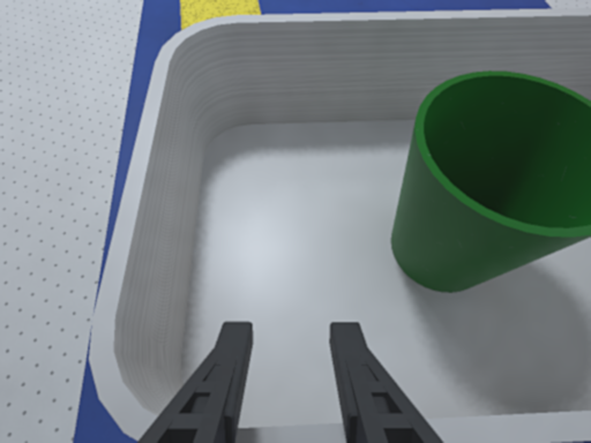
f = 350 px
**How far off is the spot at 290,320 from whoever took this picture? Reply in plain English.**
The distance from the camera to the spot at 290,320 is 0.174 metres.

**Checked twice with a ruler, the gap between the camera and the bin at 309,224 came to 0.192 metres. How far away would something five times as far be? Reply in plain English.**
It works out to 0.96 metres.

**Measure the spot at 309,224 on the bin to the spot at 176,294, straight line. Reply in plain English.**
The segment joining the spot at 309,224 on the bin and the spot at 176,294 has a length of 0.077 metres.

